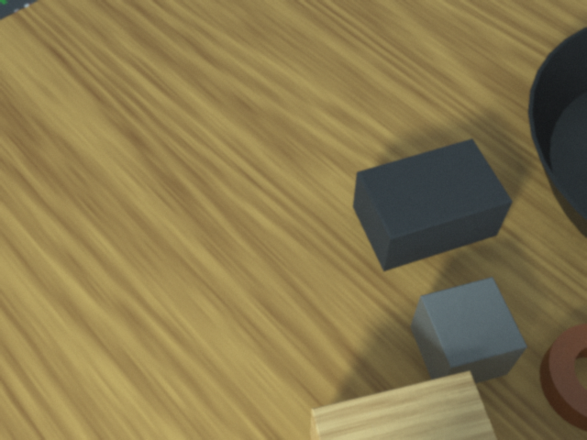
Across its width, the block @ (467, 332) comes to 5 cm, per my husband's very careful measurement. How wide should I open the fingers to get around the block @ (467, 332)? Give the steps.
Actual size ≈ 5.0 cm (as stated)
So the width is 5.0 cm.
